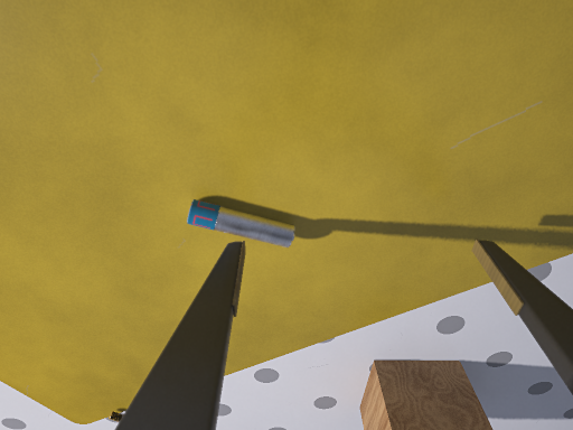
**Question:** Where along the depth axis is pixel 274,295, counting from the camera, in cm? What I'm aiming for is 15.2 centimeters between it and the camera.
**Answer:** 18.1

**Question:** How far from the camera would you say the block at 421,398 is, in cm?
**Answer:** 19.5

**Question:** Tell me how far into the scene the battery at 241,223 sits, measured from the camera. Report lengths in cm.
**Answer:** 14.5

